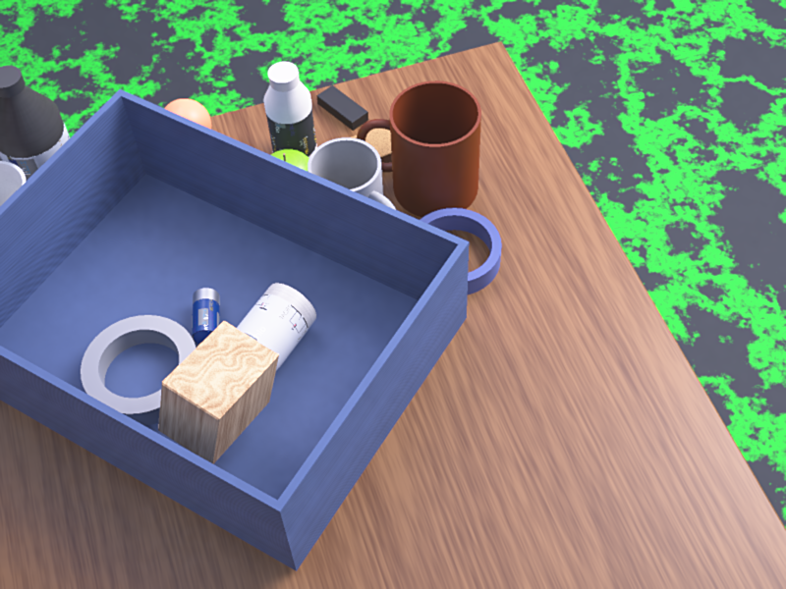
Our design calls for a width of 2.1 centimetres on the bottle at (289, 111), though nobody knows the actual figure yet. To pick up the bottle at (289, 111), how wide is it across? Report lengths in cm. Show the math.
Depth ≈ 115.4 cm
Opposite edges: (266, 113), (310, 107)
Apparent span = √((310 − 266)² + (113 − 107)²) = 44 px
Focal length ≈ 1120 px
Physical span = depth × apparent span / focal length = 115.4 × 44 / 1120 = 4.5 cm
